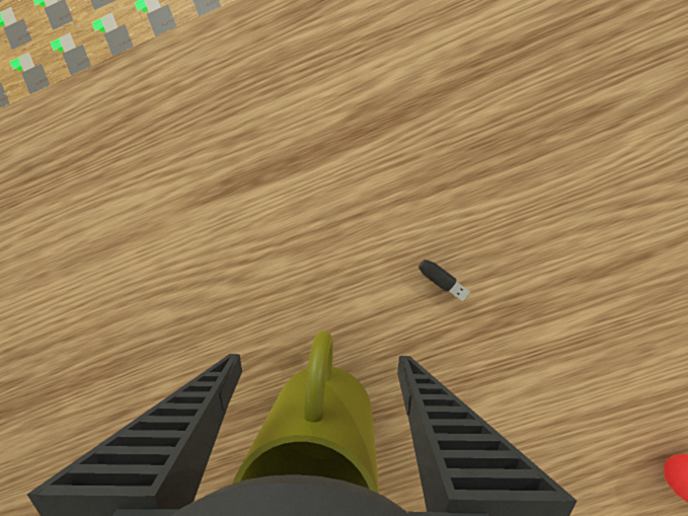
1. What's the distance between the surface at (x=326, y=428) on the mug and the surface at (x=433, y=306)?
about 0.109 meters
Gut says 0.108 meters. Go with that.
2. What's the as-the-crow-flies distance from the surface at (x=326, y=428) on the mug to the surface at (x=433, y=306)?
about 0.109 meters
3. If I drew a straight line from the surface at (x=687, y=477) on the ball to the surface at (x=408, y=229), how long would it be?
about 0.229 meters
